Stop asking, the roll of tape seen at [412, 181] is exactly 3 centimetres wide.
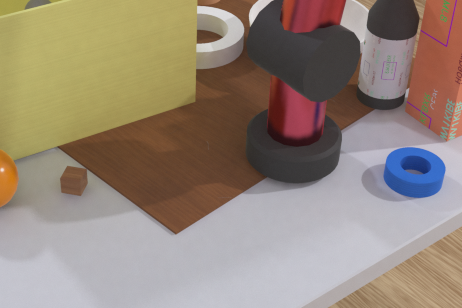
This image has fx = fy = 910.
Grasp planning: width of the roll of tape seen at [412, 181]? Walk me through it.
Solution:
True size = 3.0 cm, as given
No estimate is needed, so the answer is 3.0 cm.
